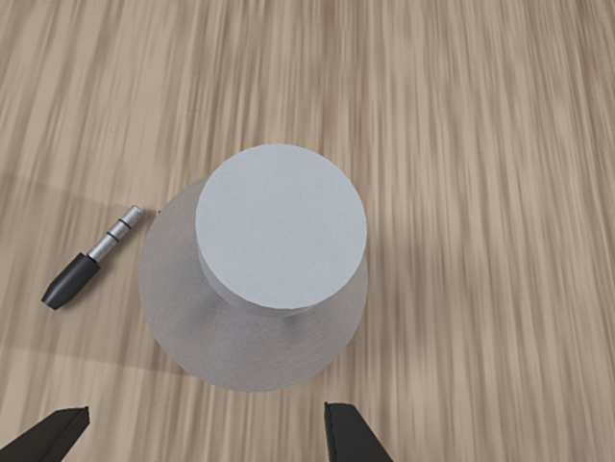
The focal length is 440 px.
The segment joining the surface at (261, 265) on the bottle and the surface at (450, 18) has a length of 0.271 metres.
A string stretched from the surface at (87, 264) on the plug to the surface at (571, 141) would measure 0.279 metres.
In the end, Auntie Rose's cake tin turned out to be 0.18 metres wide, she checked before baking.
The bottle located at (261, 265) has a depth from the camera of 0.073 metres.
